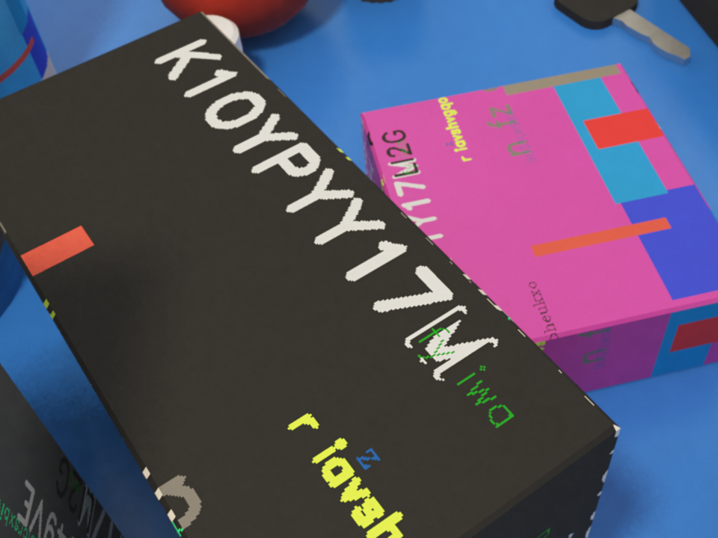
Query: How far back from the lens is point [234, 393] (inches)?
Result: 5.6 in.
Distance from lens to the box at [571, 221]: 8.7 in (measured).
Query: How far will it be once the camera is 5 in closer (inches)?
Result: 3.7 in.
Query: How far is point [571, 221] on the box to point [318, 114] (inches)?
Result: 4.2 in.
